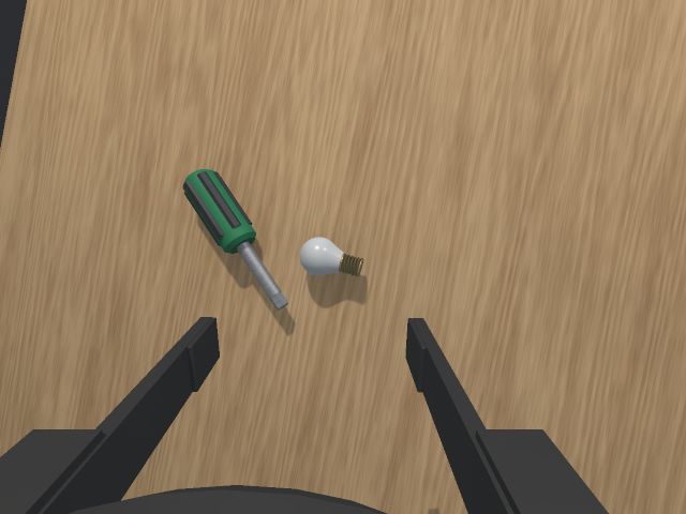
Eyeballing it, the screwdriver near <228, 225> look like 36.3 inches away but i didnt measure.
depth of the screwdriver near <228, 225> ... 9.1 inches
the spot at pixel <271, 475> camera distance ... 9.8 inches
